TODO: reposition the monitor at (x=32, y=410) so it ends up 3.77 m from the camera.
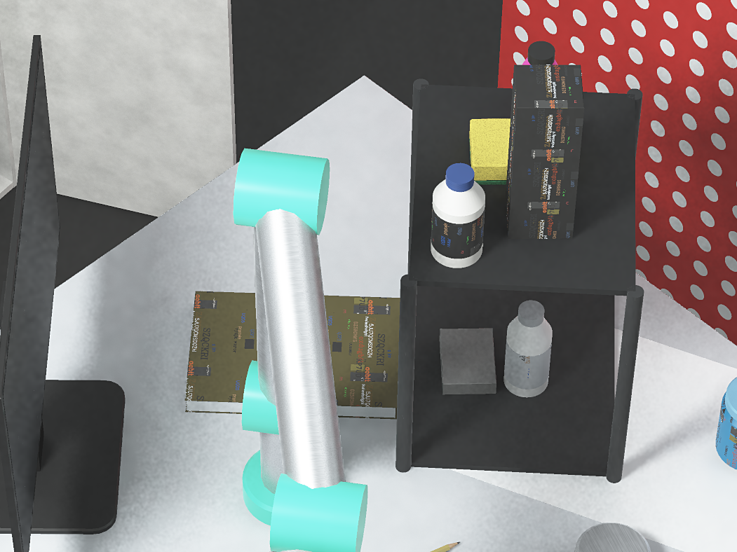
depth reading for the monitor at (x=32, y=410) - 3.24 m
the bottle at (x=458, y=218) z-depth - 3.15 m
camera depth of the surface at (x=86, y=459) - 3.43 m
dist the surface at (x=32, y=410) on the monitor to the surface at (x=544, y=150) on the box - 0.62 m
